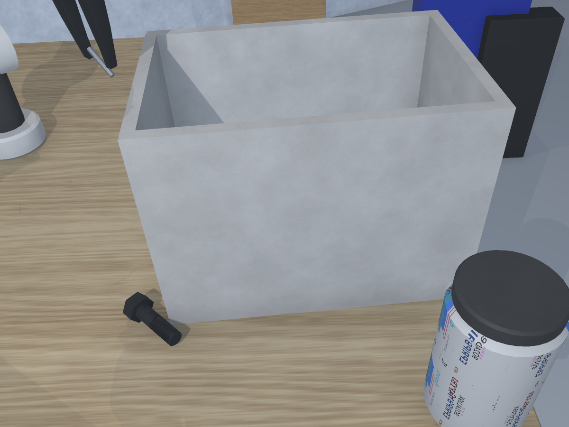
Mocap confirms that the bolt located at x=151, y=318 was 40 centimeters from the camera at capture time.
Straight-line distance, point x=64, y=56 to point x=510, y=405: 73 centimeters.
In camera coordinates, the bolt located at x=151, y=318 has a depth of 40 centimeters.
